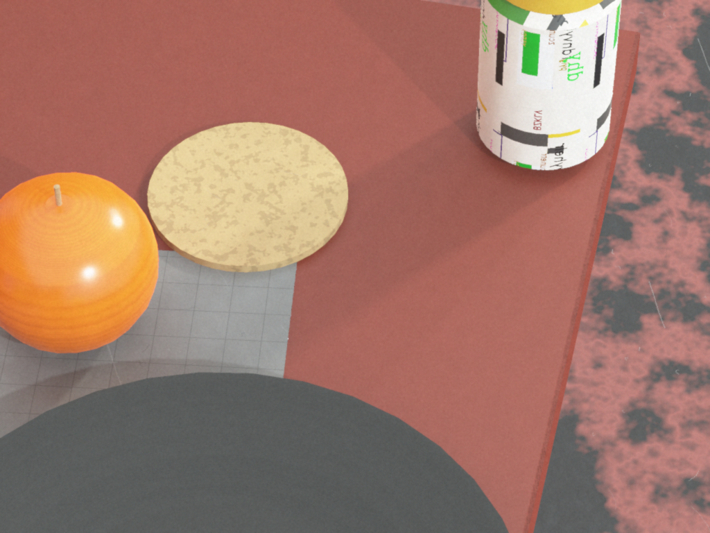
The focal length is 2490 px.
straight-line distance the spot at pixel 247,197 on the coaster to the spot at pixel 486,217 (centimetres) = 11
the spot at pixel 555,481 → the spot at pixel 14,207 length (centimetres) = 91
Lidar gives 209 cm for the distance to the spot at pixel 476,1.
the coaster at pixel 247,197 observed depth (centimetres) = 105
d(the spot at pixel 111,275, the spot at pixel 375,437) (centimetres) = 12
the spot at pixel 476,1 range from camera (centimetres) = 209
